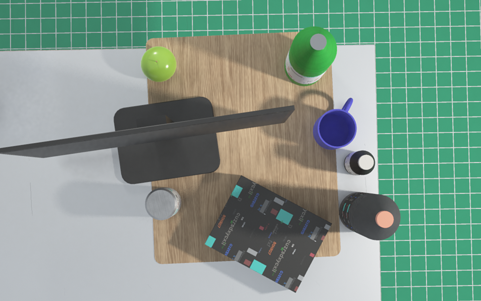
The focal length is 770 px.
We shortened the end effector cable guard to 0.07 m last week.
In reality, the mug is 0.09 m wide.
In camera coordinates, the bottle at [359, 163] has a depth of 1.56 m.
